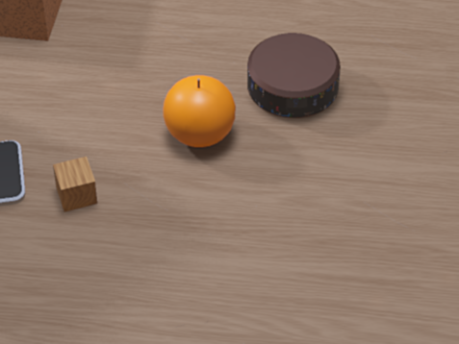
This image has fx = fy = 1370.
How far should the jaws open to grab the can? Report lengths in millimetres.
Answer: That'd be about 83 mm.
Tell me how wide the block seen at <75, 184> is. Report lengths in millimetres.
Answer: About 32 mm across.
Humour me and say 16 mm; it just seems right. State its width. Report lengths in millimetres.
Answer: 32 mm, roughly.
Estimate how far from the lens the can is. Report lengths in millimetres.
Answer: 1239 mm from the camera.
